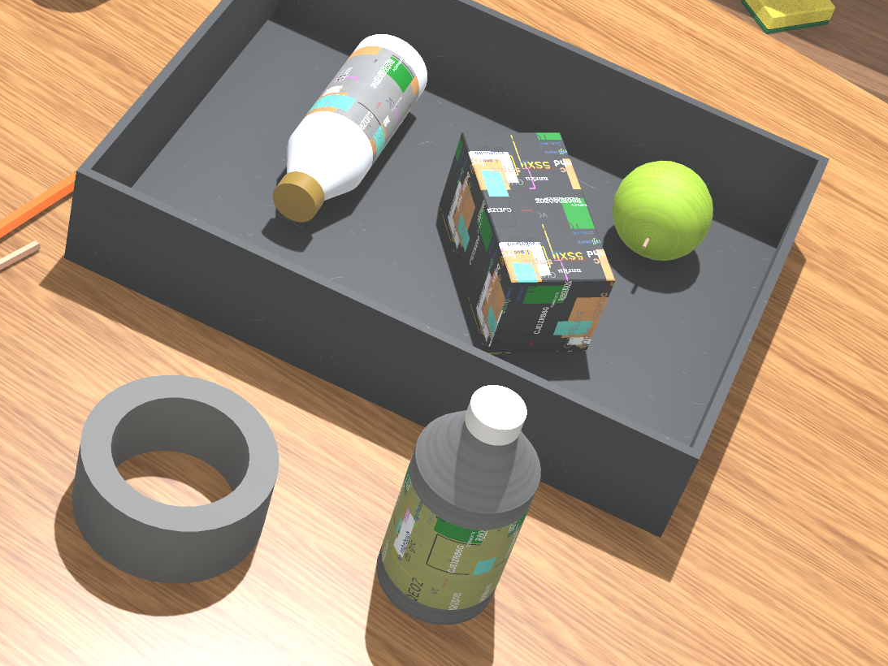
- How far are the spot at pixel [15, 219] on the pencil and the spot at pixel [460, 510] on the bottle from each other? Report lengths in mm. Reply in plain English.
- Taking depth into account, the spot at pixel [15, 219] on the pencil and the spot at pixel [460, 510] on the bottle are 370 millimeters apart.
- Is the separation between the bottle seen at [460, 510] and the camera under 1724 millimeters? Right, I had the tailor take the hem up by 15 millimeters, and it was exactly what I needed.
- Yes
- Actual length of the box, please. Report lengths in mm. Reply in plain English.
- The longest visible dimension of the box is 148 millimeters.
